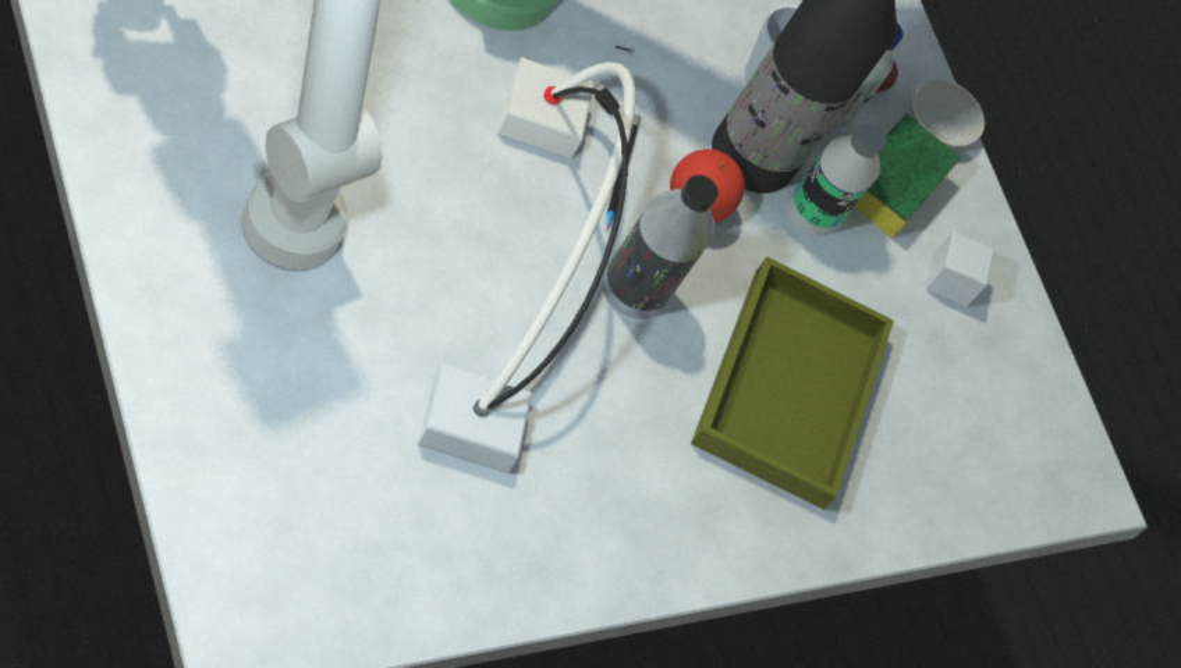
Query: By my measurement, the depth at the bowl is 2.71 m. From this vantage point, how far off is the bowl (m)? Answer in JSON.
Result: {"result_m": 2.71}
